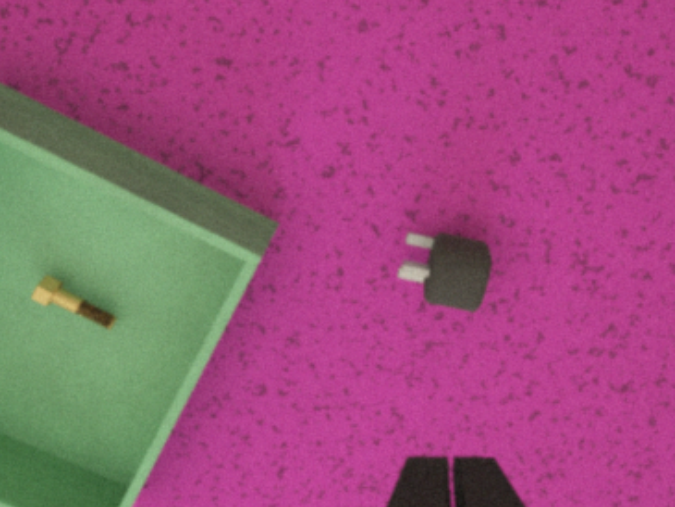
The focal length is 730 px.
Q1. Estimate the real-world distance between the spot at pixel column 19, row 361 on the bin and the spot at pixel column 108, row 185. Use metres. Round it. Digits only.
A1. 0.17

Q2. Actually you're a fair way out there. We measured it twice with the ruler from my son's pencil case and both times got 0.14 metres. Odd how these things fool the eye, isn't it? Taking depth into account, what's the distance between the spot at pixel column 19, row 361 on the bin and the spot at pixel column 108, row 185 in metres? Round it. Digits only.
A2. 0.14

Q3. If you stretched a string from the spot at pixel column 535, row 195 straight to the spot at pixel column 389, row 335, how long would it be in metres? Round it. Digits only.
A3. 0.11

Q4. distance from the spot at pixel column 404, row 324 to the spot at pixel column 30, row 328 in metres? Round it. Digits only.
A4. 0.19

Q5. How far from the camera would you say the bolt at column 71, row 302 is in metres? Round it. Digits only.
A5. 0.38

